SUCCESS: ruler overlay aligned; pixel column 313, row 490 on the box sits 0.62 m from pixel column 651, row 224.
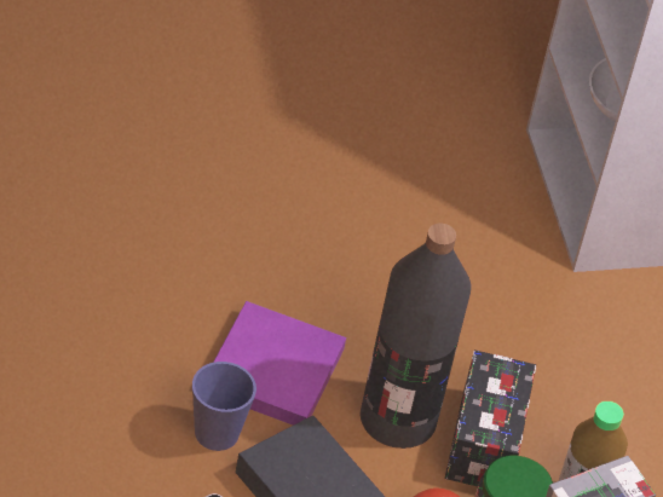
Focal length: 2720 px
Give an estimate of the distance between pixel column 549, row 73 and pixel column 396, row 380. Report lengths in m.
0.6 m
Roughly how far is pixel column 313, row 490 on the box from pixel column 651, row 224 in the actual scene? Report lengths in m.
0.62 m
